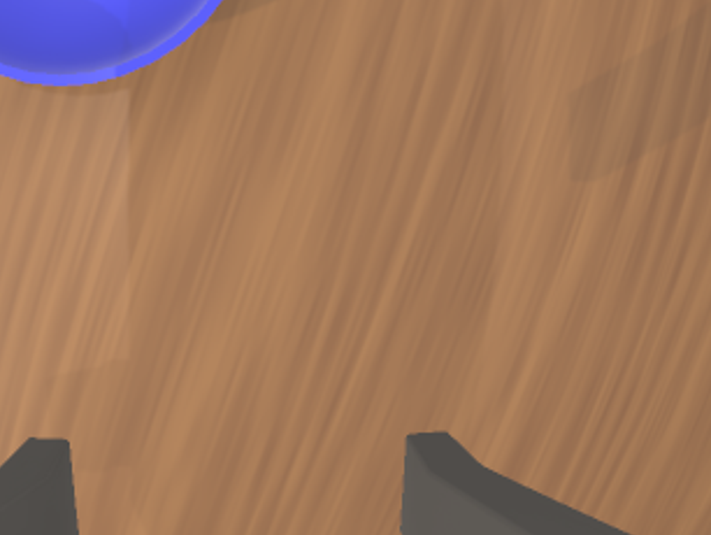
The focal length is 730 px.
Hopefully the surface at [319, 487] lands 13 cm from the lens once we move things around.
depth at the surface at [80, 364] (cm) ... 21.9
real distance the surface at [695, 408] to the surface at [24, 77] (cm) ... 25.6
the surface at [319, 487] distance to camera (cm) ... 23.9
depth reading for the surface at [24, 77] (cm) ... 17.8
